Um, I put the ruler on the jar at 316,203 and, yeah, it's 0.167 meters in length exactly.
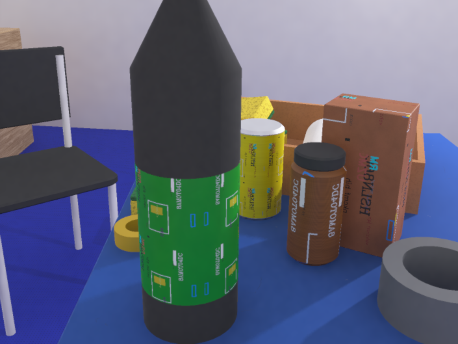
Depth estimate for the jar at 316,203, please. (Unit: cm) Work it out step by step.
Physical span = 16.7 cm (your figure)
Opposite edges: (311, 265), (320, 142)
Span in the image = sqrt((320 - 311)^2 + (265 - 142)^2) = 123 px
Focal length: about 500 px
Distance from the camera = focal length * physical span / span in the image = 500 * 16.7 / 123 = 67.9 cm
